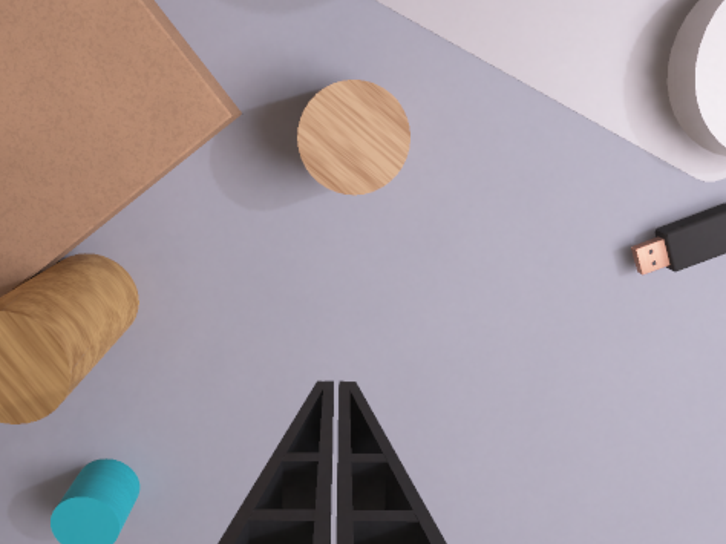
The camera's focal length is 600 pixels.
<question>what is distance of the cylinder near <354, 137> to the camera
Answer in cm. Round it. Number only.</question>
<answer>20</answer>
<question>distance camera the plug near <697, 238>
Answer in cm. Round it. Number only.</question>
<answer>24</answer>
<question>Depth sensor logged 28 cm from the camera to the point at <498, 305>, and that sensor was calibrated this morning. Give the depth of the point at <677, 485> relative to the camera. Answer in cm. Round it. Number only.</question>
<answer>31</answer>
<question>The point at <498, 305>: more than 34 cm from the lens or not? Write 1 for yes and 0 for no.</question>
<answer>0</answer>
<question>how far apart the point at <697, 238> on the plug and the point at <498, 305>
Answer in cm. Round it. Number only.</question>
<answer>9</answer>
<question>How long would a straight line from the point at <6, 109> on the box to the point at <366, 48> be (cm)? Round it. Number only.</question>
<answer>14</answer>
